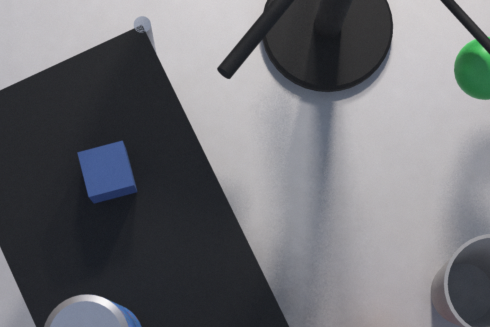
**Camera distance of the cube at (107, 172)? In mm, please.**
Around 729 mm

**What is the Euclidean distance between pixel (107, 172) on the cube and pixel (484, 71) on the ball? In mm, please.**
Around 268 mm

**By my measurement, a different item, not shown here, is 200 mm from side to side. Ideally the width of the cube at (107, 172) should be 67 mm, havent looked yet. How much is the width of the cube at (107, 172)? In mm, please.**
Around 34 mm

